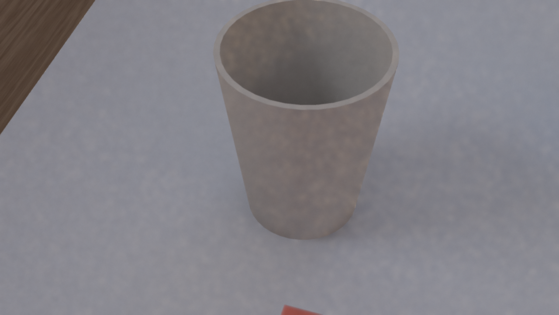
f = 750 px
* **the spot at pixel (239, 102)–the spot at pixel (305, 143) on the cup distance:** 34 mm
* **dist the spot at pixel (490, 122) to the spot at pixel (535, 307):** 134 mm
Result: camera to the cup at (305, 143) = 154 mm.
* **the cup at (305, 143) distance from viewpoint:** 154 mm
